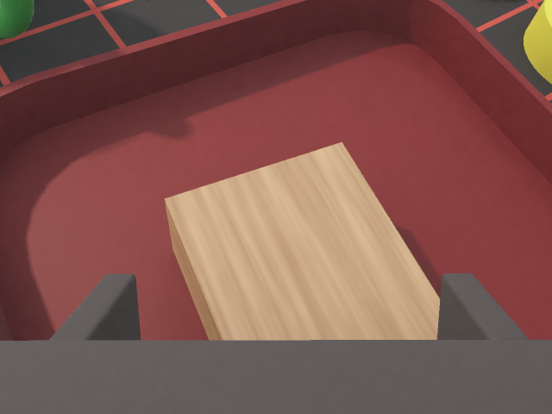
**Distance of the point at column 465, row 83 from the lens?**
219 mm.

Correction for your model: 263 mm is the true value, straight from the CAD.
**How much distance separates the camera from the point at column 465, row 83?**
263 mm.

